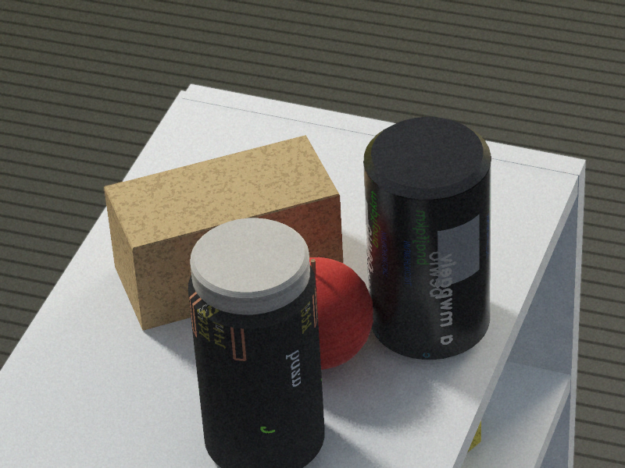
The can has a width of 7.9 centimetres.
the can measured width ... 7.9 centimetres
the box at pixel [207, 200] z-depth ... 158.4 centimetres
